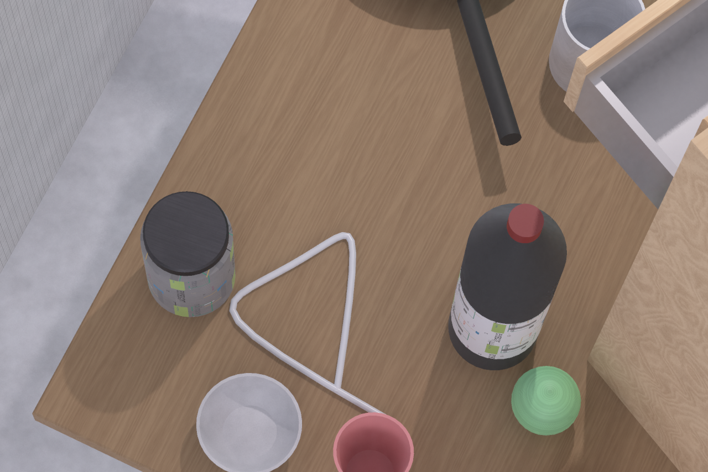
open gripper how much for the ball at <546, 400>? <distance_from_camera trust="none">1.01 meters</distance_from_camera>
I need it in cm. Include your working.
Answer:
Depth ≈ 207.6 cm
Endpoints: (521, 376), (570, 425)
Apparent size = √((570 − 521)² + (425 − 376)²) = 69 px
Focal length ≈ 2200 px
Real size = depth × apparent size ÷ focal length = 207.6 × 69 ÷ 2200 = 6.5 cm
